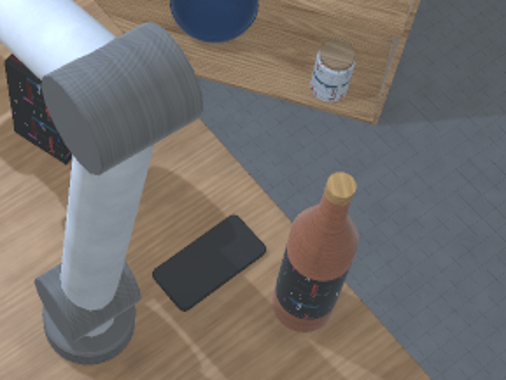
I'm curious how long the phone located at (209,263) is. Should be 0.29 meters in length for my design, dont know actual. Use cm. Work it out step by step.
Distance ≈ 142.6 cm
Opposite edges: (166, 293), (251, 231)
Size in the image = √((251 − 166)² + (293 − 231)²) = 105 px
Focal length ≈ 1130 px
Real size = distance × size in the image / focal length = 142.6 × 105 / 1130 = 13.3 cm
